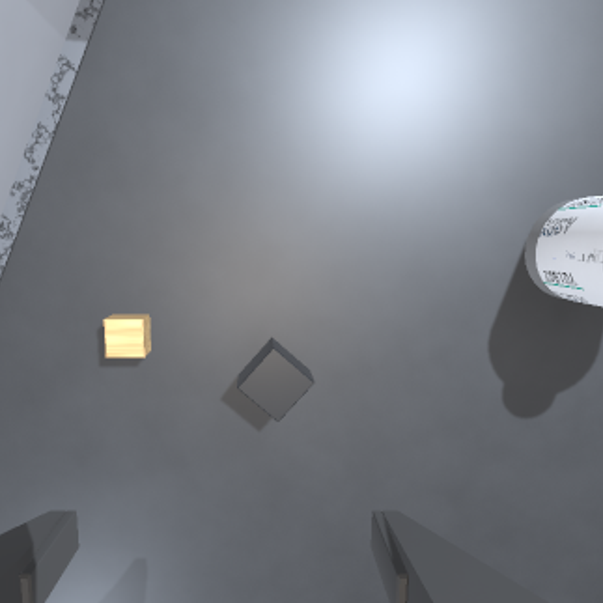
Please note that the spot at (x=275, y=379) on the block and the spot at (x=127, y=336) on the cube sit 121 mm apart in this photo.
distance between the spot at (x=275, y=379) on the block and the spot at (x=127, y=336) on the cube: 121 mm
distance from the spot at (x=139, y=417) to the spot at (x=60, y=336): 95 mm
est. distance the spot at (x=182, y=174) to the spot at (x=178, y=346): 140 mm
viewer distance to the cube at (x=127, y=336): 427 mm
